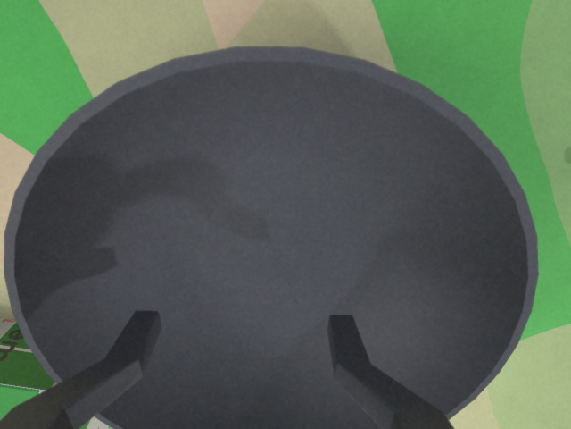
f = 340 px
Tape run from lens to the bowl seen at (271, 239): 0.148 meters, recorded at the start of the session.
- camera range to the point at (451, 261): 0.133 meters
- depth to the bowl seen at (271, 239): 0.148 meters
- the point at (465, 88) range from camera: 0.125 meters
